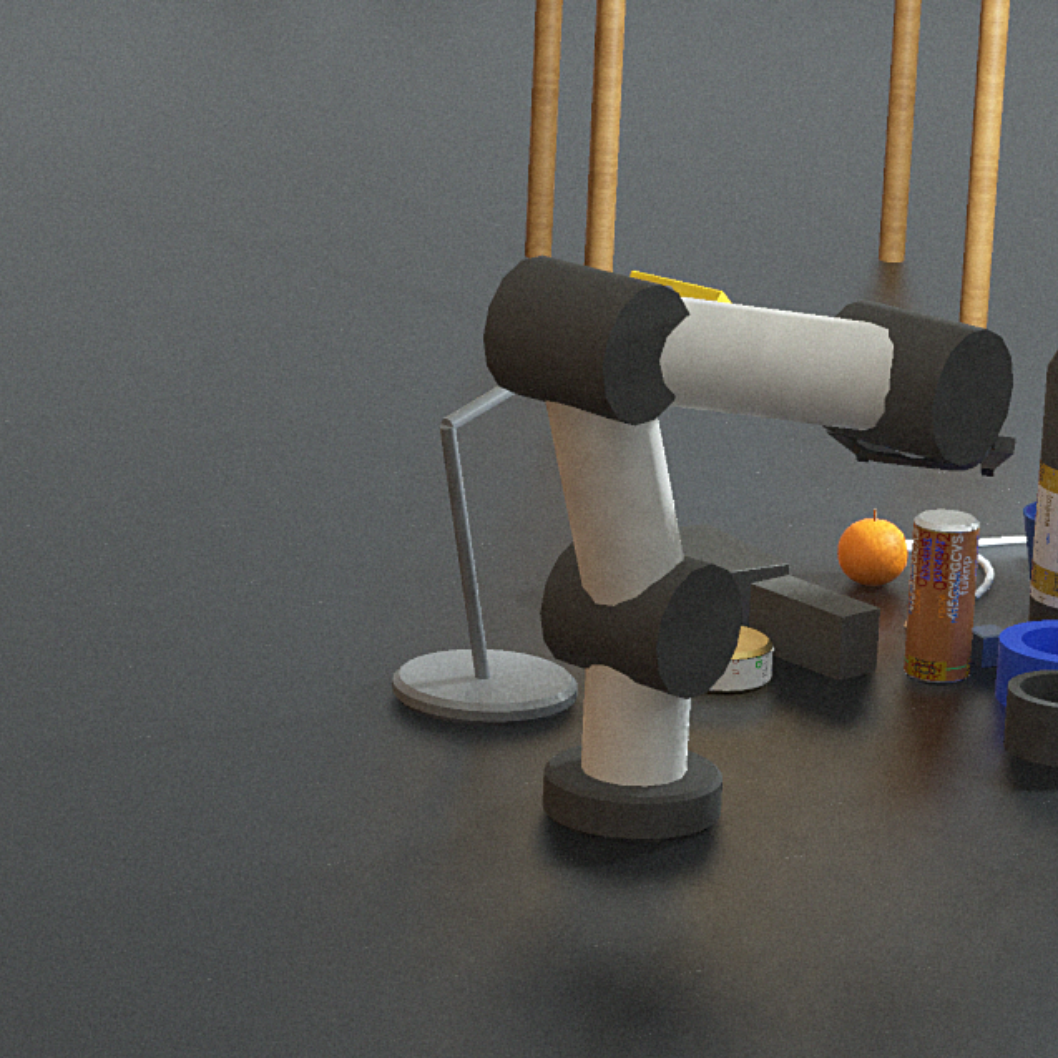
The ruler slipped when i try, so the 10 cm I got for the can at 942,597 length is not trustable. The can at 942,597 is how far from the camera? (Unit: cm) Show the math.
True span ~ 14.1 cm
Edges: (935, 685), (947, 511)
Span in pixels = sqrt((947 - 935)**2 + (685 - 511)**2) = 174 px
Focal length ~ 5250 px
Distance from the camera = focal length * true span / span in pixels = 5250 * 14.1 / 174 = 425.4 cm
